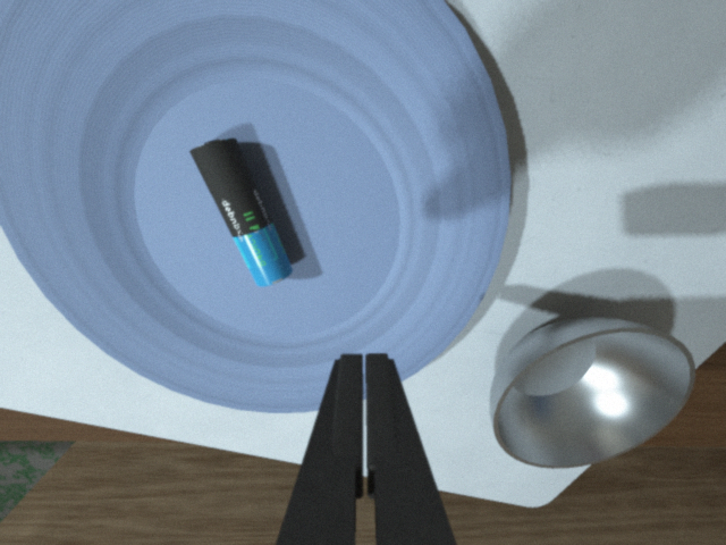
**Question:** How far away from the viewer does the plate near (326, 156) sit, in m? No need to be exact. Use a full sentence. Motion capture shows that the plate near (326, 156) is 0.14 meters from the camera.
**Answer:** Along the camera's viewing axis, the plate near (326, 156) is 0.14 meters out.

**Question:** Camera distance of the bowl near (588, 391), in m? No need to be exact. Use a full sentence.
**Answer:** In camera coordinates, the bowl near (588, 391) has a depth of 0.21 meters.

